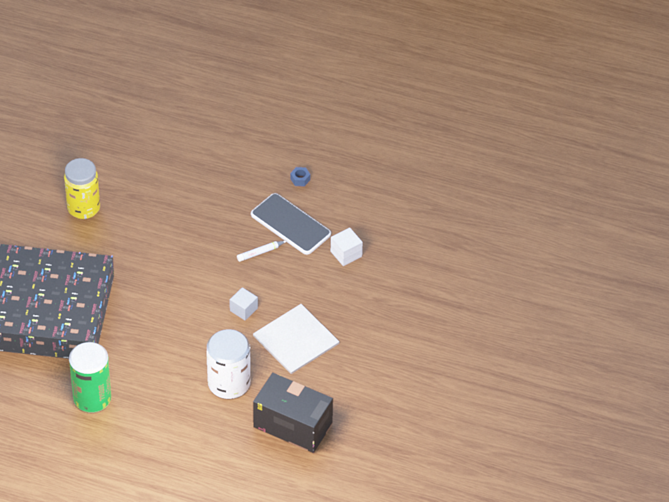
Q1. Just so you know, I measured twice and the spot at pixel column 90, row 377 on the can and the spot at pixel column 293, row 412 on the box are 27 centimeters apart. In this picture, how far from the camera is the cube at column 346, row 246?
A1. 370 centimeters

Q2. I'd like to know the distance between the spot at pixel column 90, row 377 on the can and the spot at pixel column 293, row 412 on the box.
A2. 27 centimeters

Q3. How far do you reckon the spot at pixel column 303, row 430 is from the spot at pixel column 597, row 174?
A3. 65 centimeters

